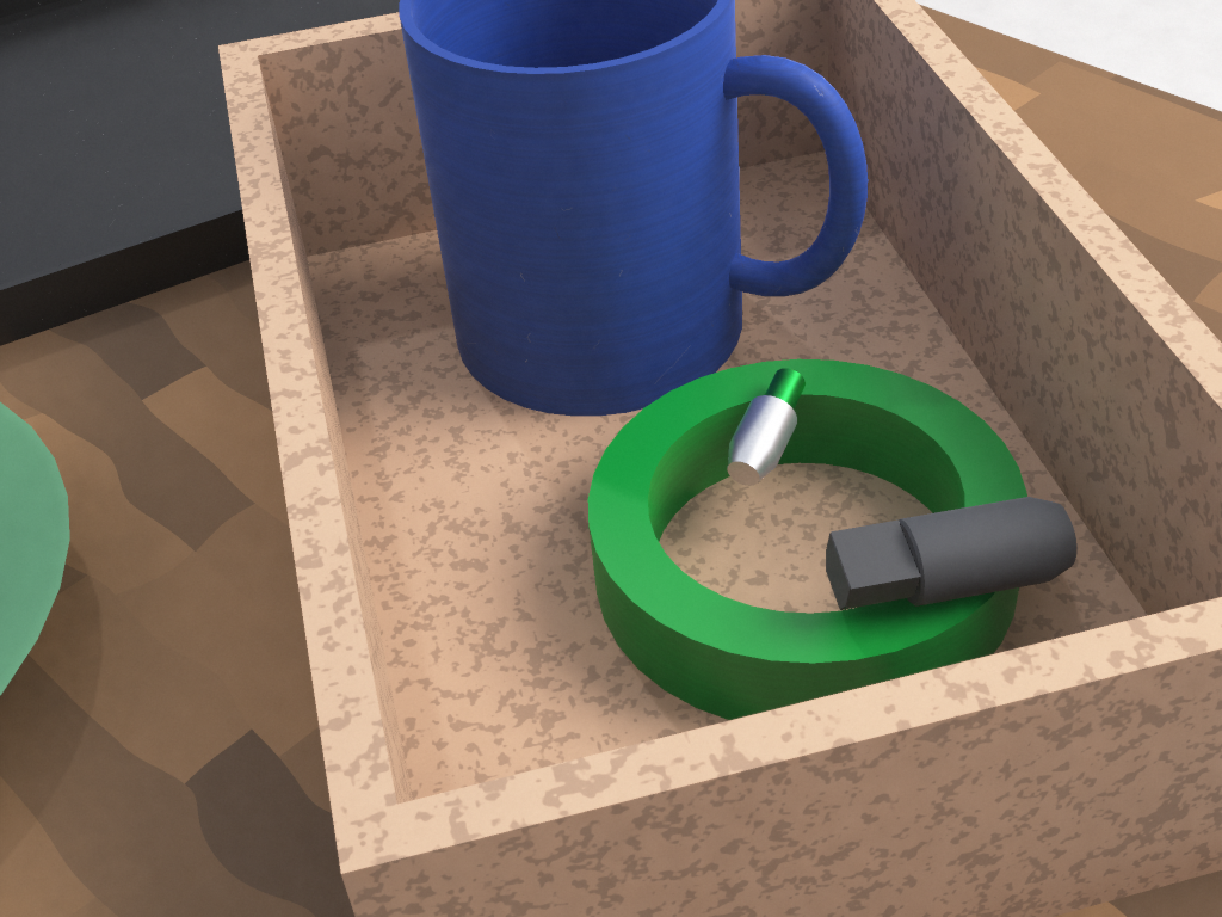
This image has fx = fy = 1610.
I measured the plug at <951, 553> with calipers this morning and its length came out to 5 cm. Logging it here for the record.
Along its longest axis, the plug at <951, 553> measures 5 cm.
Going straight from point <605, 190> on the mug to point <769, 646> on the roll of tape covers 11 cm.
